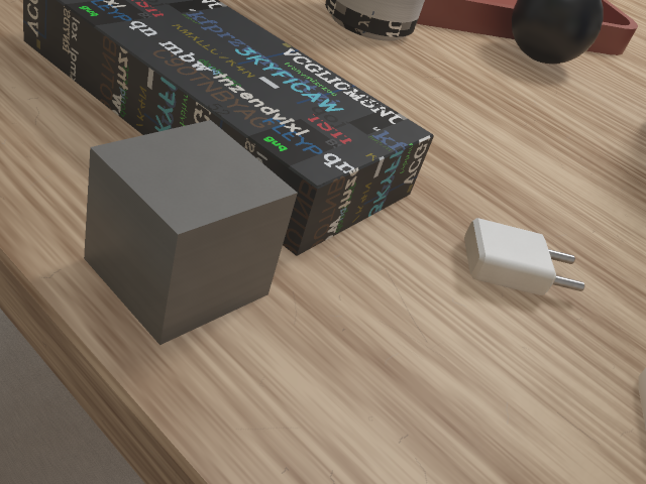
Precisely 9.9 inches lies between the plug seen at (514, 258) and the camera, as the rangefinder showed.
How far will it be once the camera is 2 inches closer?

That comes to 7.9 inches.

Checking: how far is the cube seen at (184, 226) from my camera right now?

The camera is 6.8 inches from the cube seen at (184, 226).

